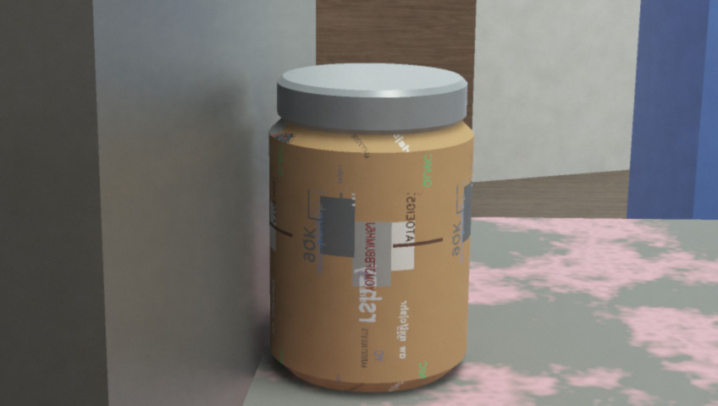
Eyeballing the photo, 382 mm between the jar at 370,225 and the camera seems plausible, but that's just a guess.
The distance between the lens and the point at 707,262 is 608 mm.
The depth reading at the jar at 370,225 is 429 mm.
